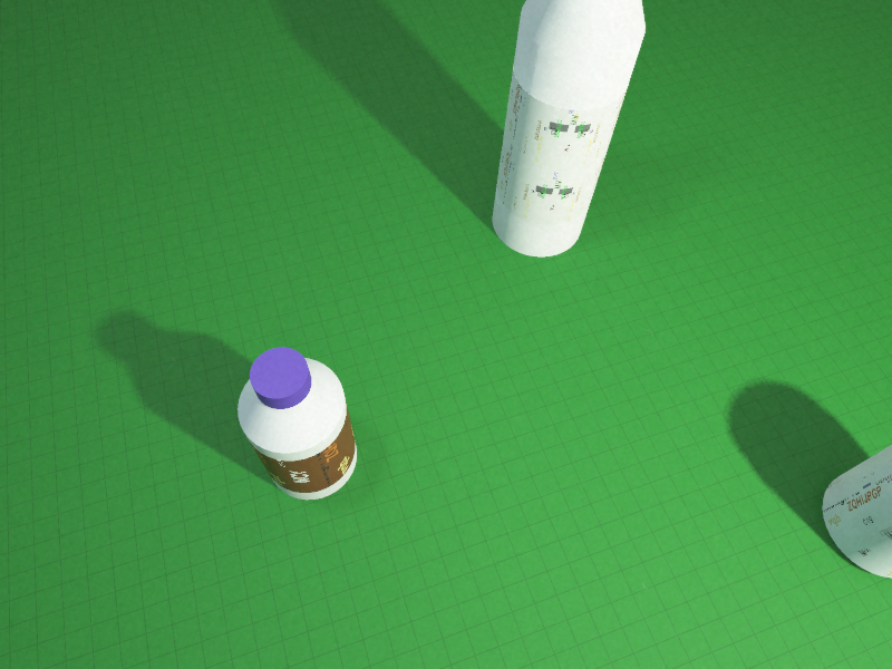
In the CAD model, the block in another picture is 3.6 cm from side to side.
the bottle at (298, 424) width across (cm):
5.6
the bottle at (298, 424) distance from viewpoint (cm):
35.1
